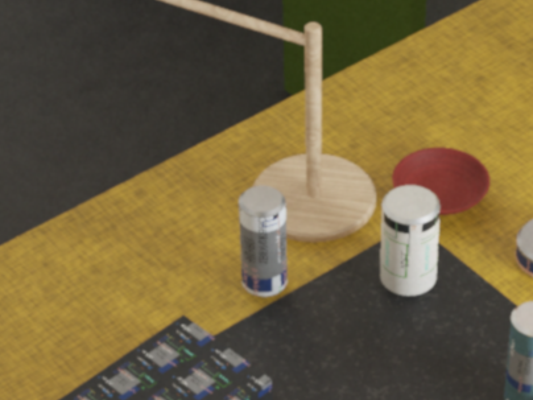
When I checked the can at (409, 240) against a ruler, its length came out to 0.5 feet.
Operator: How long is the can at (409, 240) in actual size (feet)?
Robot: 0.5 feet
